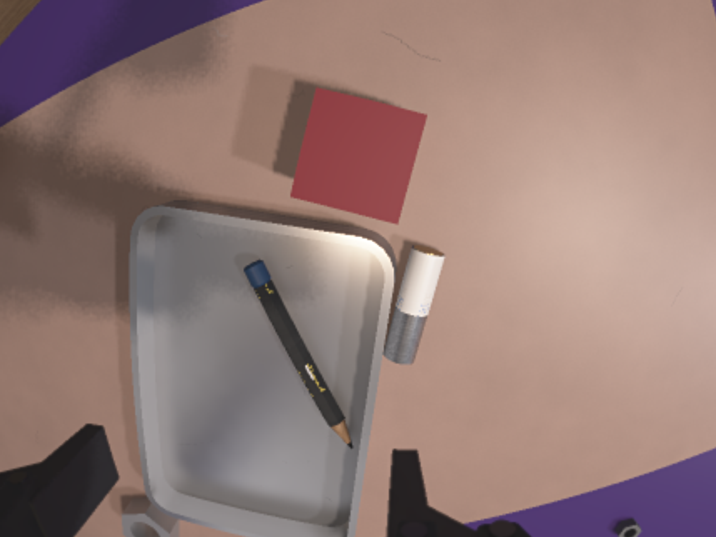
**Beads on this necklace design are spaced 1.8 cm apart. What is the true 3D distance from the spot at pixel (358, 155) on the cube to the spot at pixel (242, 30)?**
8.7 cm.

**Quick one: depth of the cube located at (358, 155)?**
17.2 cm.

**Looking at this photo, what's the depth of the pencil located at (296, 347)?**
22.2 cm.

